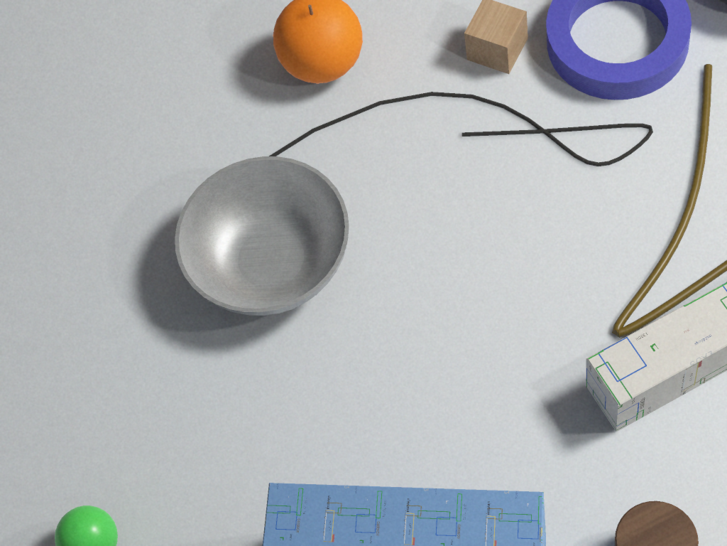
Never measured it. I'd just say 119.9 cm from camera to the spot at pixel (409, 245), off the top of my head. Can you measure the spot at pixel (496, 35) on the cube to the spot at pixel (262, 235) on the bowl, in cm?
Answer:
23.7 cm
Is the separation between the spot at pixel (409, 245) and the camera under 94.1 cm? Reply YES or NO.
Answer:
NO
